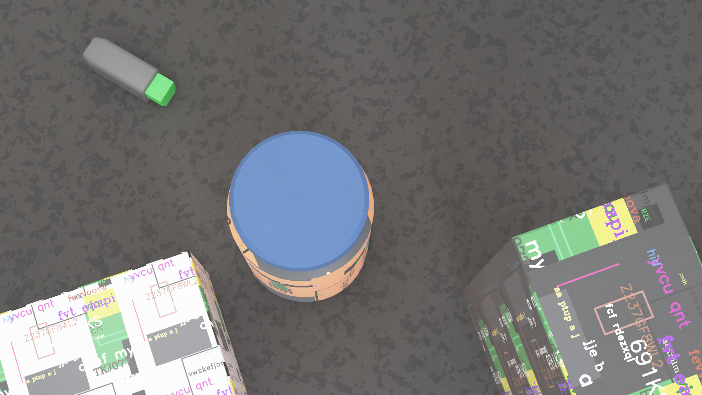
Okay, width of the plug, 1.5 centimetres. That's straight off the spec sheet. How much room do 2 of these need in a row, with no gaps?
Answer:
3 centimetres
